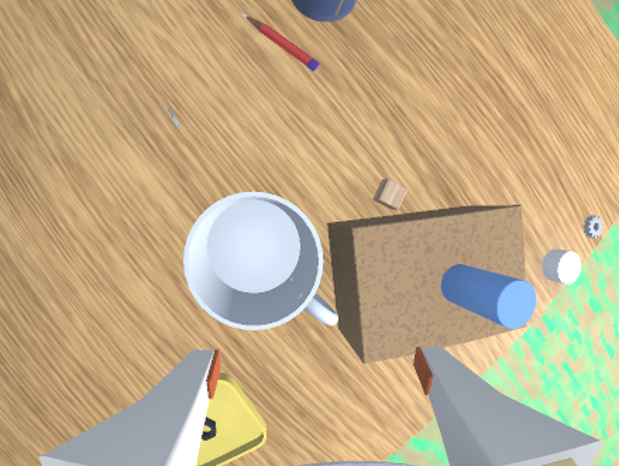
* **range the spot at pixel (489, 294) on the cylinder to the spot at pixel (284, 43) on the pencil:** 27.4 cm.
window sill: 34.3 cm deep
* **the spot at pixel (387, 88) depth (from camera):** 38.7 cm.
